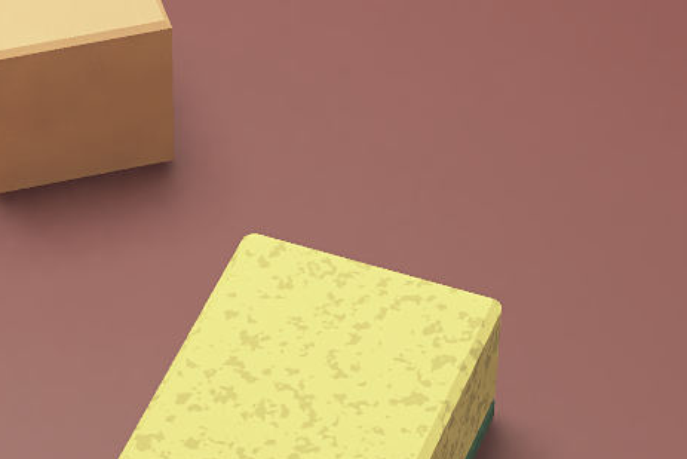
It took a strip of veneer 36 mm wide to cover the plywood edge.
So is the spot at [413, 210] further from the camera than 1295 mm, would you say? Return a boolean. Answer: False
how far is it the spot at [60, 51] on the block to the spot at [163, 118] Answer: 35 mm.
